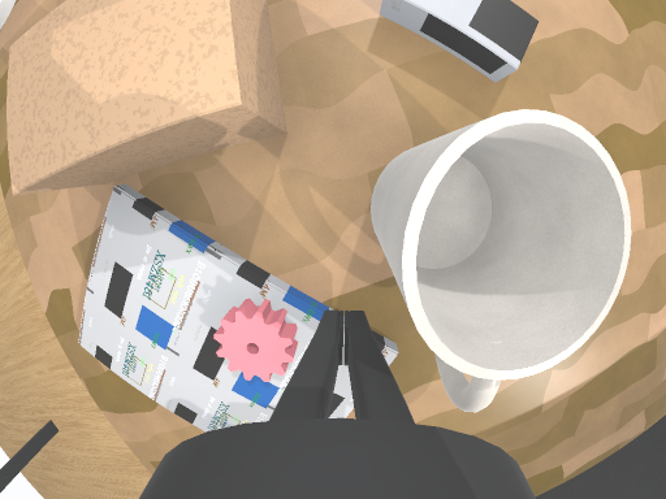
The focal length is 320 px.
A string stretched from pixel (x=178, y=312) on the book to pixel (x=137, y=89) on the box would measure 0.12 m.
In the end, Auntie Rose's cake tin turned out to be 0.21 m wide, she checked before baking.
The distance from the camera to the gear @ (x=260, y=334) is 0.15 m.
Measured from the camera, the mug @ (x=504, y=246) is 0.13 m away.
